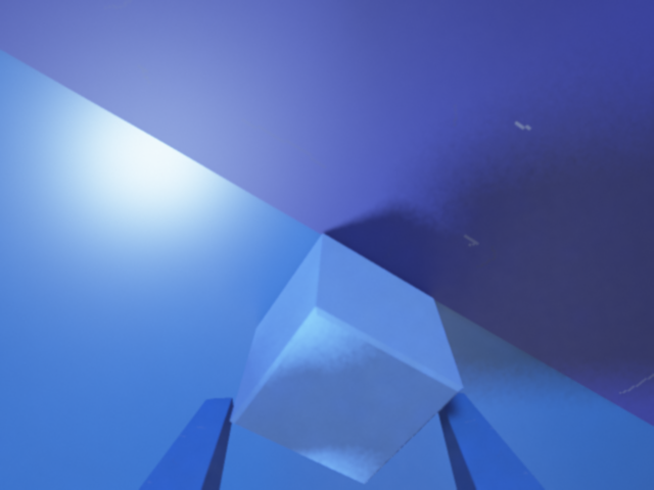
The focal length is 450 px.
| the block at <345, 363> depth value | 9.4 centimetres |
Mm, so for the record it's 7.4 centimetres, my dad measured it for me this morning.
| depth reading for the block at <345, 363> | 7.4 centimetres |
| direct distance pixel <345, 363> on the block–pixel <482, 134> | 5 centimetres |
